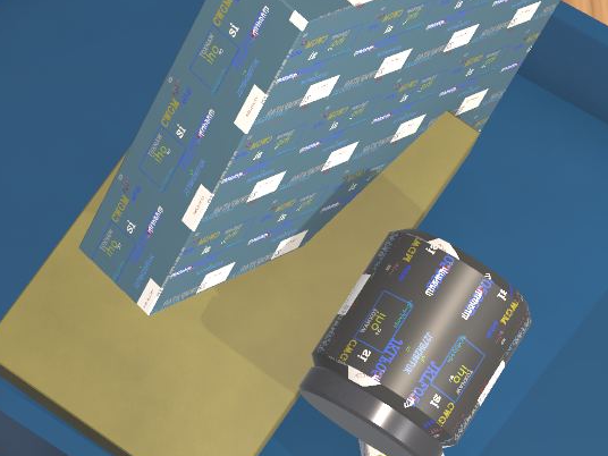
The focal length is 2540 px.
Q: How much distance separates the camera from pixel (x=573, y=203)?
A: 148.2 centimetres.
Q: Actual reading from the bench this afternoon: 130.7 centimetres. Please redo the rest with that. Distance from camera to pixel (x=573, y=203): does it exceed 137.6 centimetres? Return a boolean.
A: False
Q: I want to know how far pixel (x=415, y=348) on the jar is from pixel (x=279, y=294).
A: 9.5 centimetres.
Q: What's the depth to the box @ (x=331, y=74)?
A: 107.5 centimetres.
